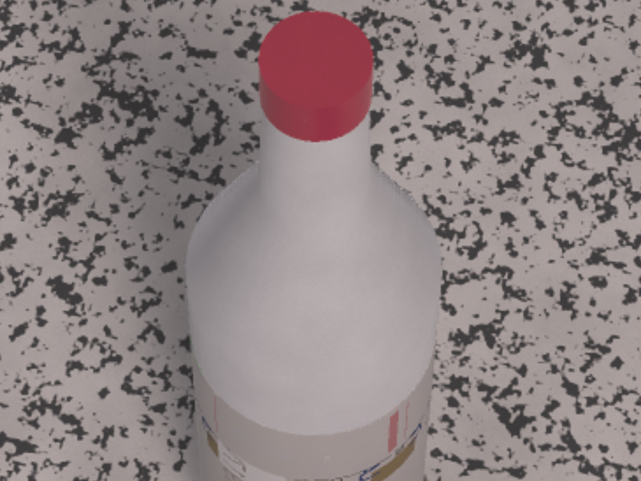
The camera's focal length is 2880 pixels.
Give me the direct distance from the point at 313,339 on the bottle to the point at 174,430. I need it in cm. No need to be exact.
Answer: 22
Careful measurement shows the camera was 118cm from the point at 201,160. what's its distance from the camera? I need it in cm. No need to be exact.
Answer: 118
